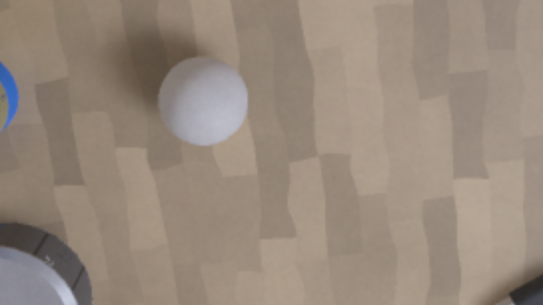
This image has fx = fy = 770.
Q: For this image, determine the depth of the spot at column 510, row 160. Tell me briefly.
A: 40 centimetres or so.
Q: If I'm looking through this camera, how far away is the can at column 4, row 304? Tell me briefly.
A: Approximately 39.9 centimetres.
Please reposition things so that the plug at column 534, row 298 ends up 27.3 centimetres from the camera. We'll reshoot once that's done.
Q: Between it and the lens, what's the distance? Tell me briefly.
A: It's about 41.6 centimetres away.
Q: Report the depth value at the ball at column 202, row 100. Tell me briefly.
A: I'd estimate 34.8 centimetres.
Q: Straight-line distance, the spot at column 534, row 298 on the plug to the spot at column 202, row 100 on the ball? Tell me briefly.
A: approx 21.2 centimetres
